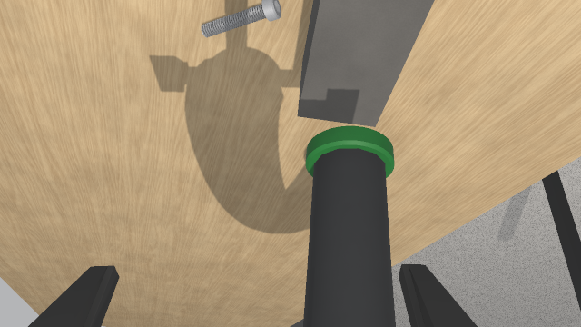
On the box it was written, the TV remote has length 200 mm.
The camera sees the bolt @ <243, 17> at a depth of 283 mm.
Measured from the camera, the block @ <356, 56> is 243 mm away.
